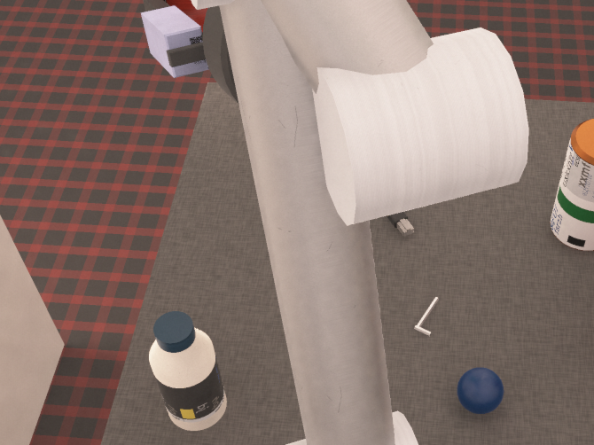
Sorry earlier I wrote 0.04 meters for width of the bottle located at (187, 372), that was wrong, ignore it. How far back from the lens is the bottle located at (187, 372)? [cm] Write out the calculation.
Real size: about 4.8 cm
Opposite edges: (156, 380), (216, 360)
Size in the image = sqrt((216 - 156)^2 + (380 - 360)^2) = 63 px
Focal length: about 880 px
Depth = focal length * real size / size in the image = 880 * 4.8 / 63 = 67.0 cm
